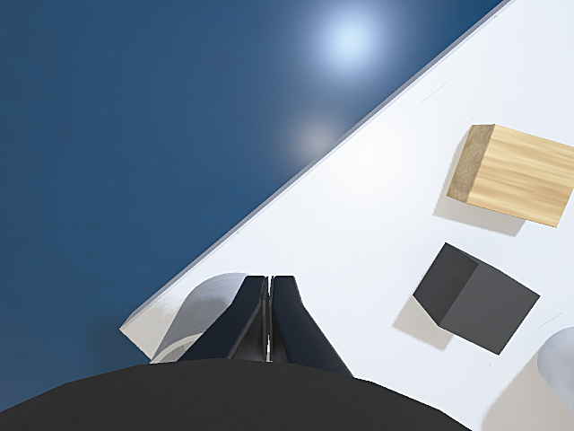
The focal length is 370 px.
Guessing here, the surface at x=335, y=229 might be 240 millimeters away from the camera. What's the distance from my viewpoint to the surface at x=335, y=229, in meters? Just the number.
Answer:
0.262
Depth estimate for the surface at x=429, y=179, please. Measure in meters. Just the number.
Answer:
0.256
